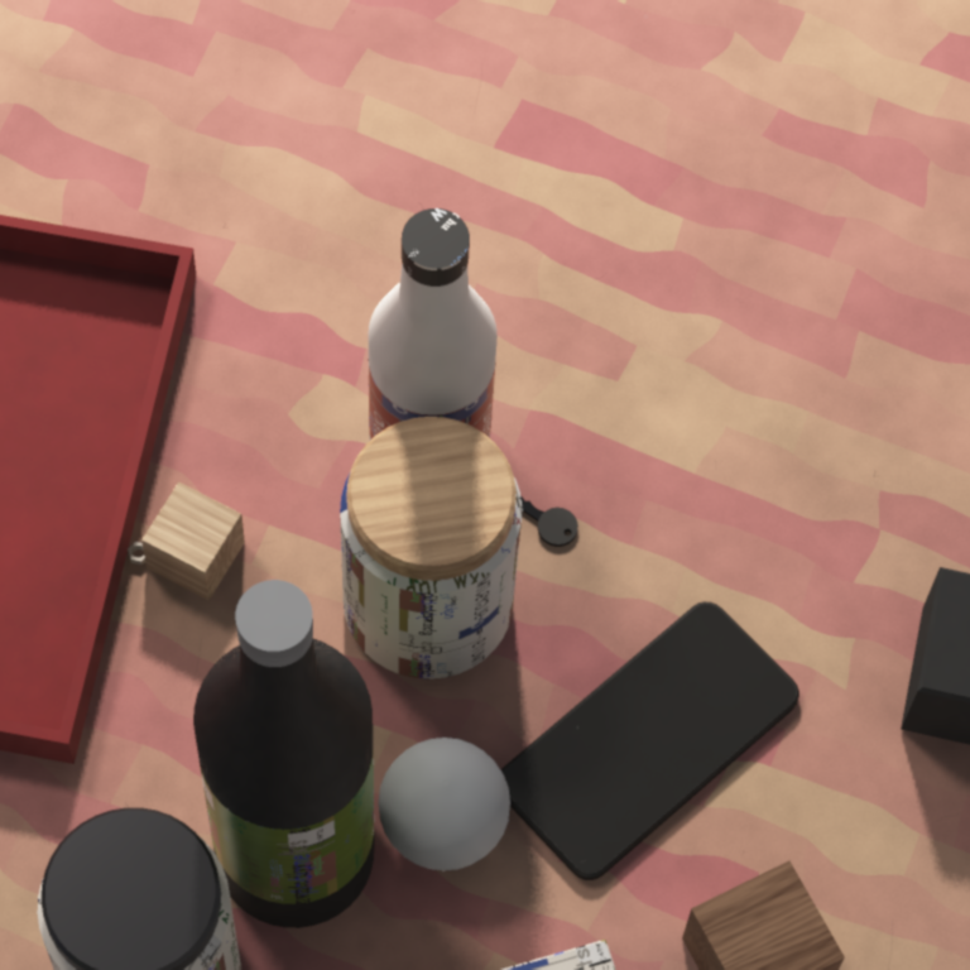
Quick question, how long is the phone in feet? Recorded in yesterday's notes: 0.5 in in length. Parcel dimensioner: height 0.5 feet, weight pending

I think there's been a mix-up: it looks like 0.5 feet, not 0.5 in.

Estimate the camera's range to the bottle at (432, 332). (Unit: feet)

About 4.6 feet.

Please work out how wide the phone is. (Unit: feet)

About 0.2 feet.

